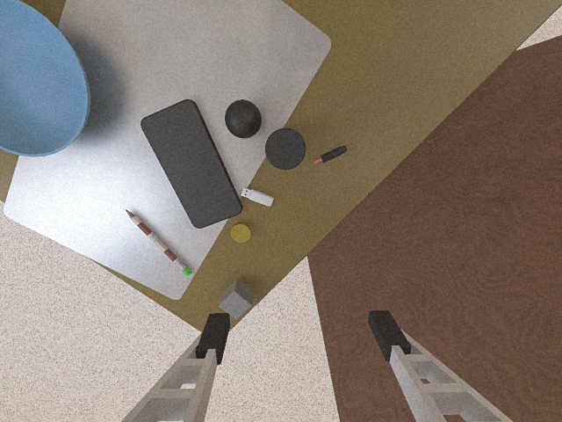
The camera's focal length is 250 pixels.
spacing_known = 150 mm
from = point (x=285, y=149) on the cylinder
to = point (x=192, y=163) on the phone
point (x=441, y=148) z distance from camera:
893 mm.
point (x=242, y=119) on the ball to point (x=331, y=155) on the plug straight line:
121 mm.
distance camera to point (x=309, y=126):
322 mm.
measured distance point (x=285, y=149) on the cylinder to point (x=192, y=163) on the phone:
150 mm.
